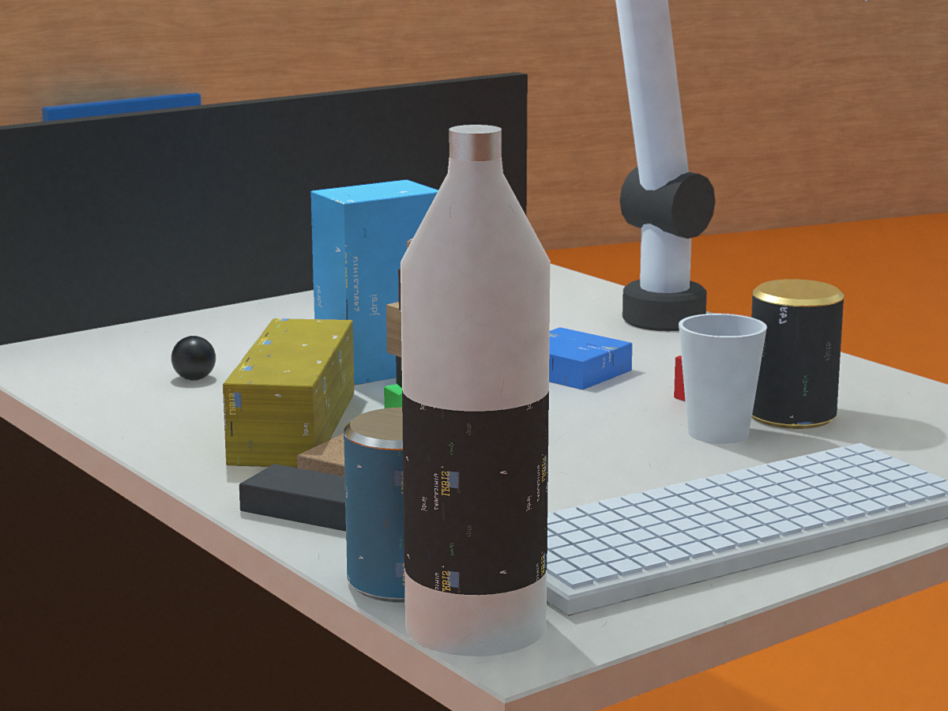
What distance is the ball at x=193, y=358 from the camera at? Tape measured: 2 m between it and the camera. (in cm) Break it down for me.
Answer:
Depth = 200.0 cm (your figure)
So the depth is 200.0 cm.
